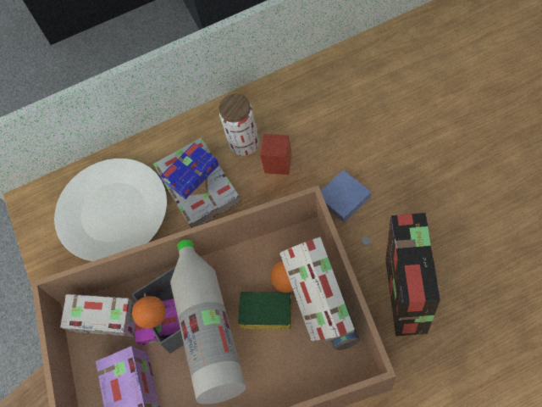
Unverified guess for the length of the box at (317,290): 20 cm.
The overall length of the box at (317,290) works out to 18 cm.
